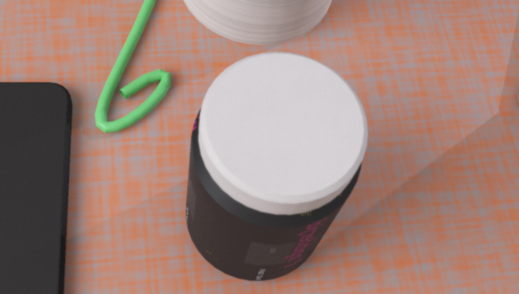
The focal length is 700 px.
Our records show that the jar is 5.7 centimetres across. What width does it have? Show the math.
True size ≈ 5.7 cm (given)
There's nothing to calculate: the width is 5.7 cm.
